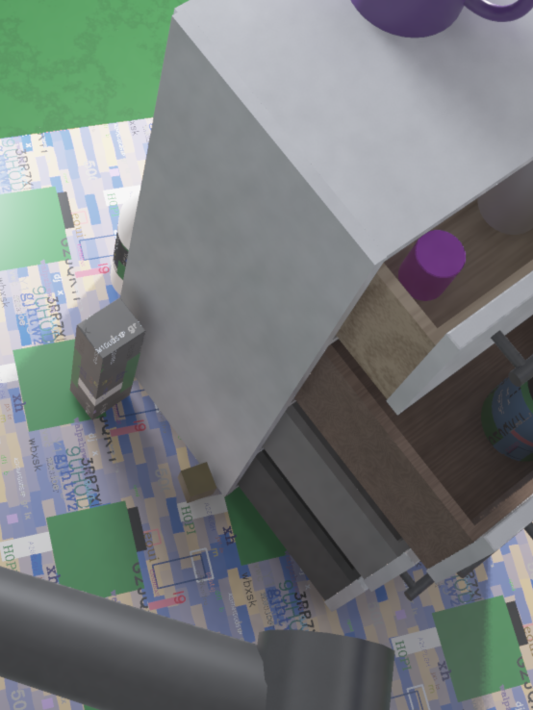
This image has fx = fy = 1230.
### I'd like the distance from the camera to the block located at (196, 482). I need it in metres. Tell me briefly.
It's about 1.205 metres away.

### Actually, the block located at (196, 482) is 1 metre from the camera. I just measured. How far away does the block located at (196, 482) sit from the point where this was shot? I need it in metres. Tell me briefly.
It's 1 metre away.

